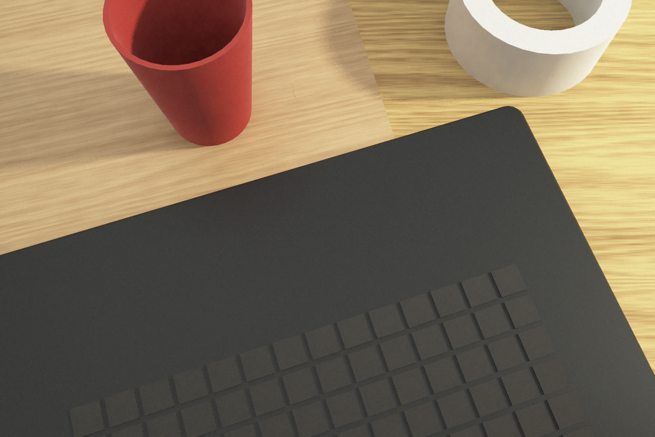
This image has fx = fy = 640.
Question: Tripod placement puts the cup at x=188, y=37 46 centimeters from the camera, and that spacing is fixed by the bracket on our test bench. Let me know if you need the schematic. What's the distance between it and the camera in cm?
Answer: 46 cm

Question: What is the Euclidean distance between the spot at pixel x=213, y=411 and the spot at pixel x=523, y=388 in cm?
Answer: 19.6 cm

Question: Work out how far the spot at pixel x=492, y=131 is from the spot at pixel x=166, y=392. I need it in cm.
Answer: 29.1 cm

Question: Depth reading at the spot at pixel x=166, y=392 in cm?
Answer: 40.2 cm

